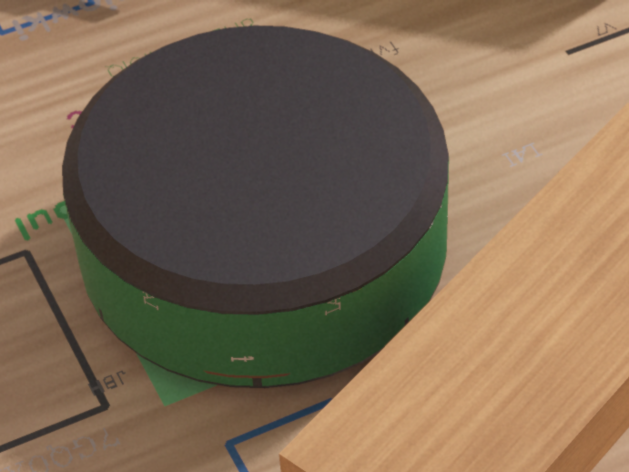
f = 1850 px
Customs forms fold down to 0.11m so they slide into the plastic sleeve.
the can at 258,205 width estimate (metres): 0.082
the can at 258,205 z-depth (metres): 0.396
